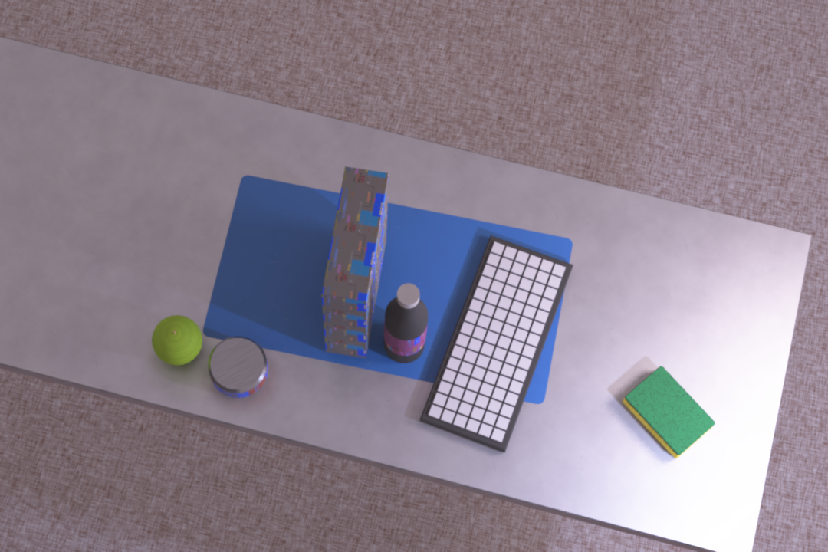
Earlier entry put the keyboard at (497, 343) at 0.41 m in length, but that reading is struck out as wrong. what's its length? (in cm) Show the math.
Distance from the camera ≈ 239.8 cm
Endpoints: (462, 436), (532, 250)
Size in pixels = sqrt((532 - 462)^2 + (436 - 250)^2) = 199 px
Focal length ≈ 1650 px
Real size = distance from the camera * size in pixels / focal length = 239.8 * 199 / 1650 = 28.9 cm
